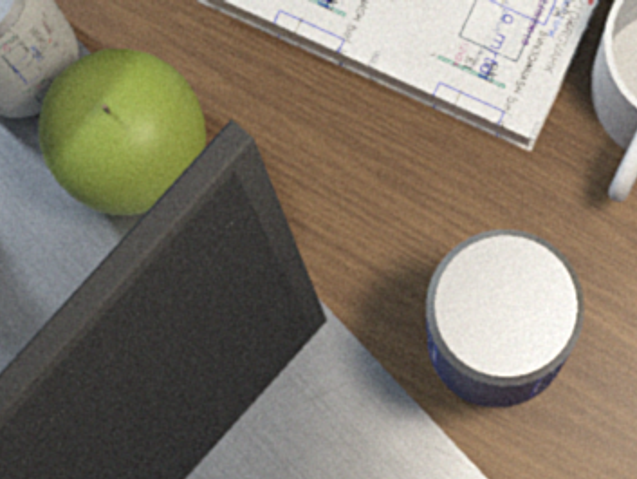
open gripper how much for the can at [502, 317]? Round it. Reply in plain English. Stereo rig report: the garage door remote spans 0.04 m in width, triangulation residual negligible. Something like 0.07 m.
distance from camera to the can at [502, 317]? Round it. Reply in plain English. The can at [502, 317] sits about 0.8 m away.
